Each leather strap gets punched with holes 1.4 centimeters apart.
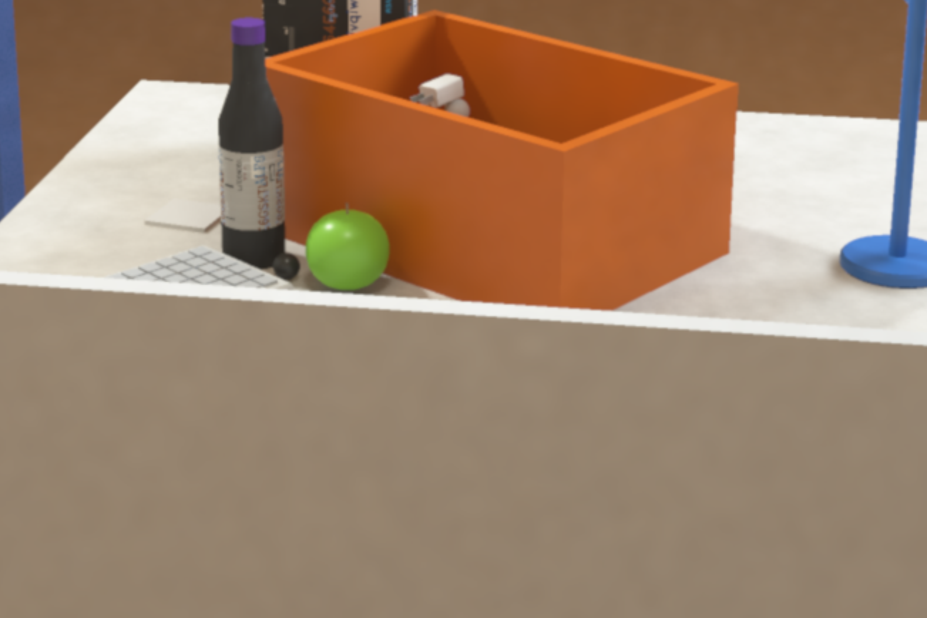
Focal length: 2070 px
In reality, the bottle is 6 centimeters wide.
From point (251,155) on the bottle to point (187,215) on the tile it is 18 centimeters.
